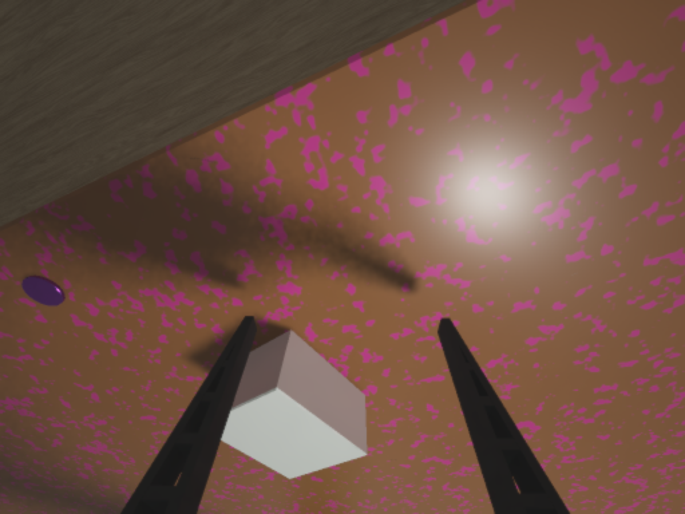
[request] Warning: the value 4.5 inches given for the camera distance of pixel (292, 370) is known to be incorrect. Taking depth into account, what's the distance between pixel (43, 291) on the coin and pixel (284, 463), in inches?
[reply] 6.8 inches
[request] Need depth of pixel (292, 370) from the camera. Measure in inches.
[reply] 6 inches
